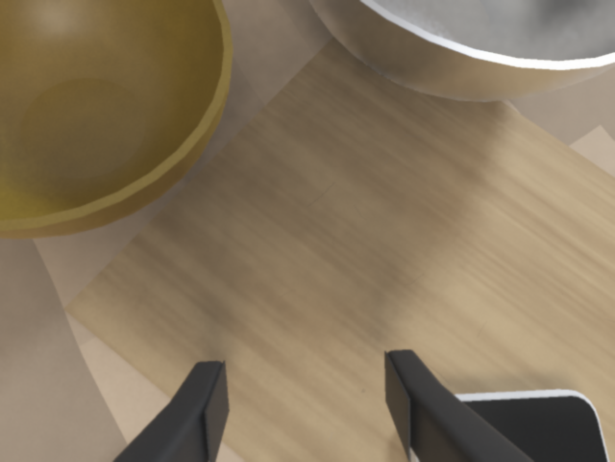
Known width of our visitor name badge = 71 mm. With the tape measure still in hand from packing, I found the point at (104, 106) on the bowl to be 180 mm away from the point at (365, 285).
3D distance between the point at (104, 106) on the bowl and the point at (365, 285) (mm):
180
